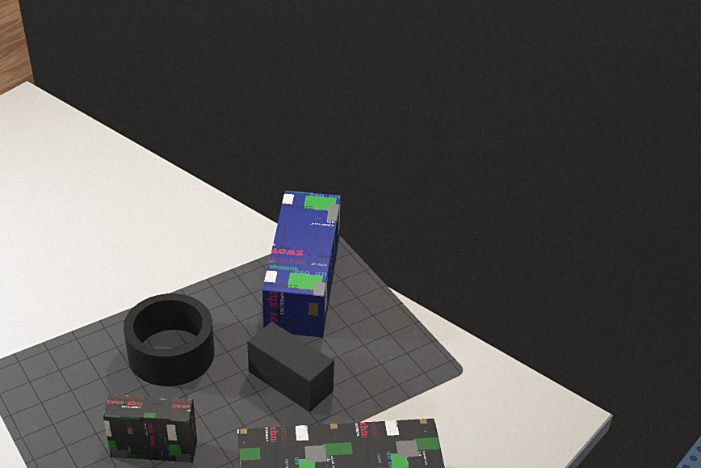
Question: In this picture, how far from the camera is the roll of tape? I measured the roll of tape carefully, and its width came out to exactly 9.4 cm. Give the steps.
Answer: Physical size = 9.4 cm (given)
Edges: (125, 343), (212, 336)
Size in the image = √((212 - 125)² + (343 - 336)²) = 87 px
Focal length ≈ 1110 px
Depth = focal length × physical size / size in the image = 1110 × 9.4 / 87 = 119.9 cm
